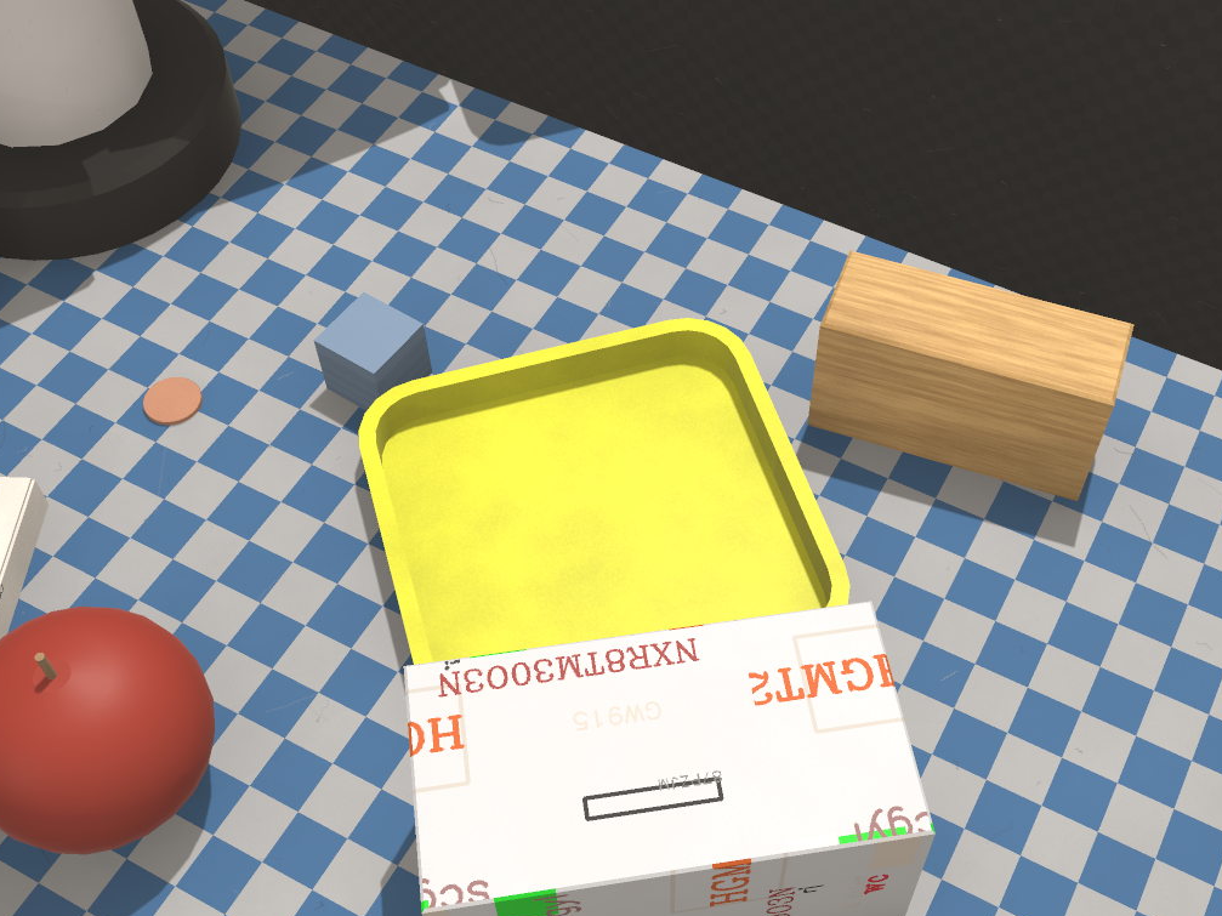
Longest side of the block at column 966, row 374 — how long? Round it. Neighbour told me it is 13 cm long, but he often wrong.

Approximately 9 cm

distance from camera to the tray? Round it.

Approximately 53 cm

